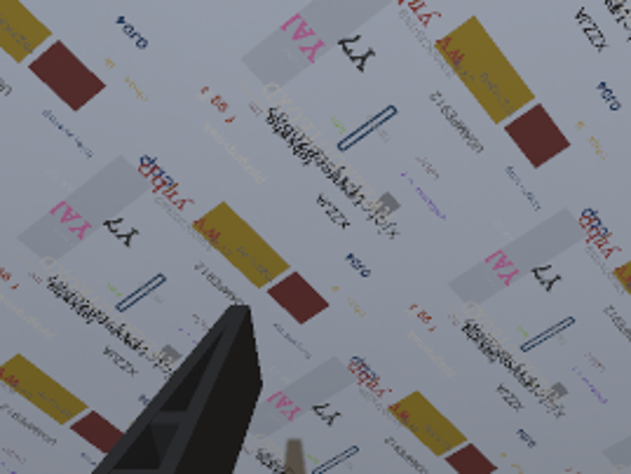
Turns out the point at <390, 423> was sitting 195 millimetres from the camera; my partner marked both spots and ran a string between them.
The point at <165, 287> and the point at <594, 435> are 107 millimetres apart.
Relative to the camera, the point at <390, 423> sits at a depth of 195 millimetres.
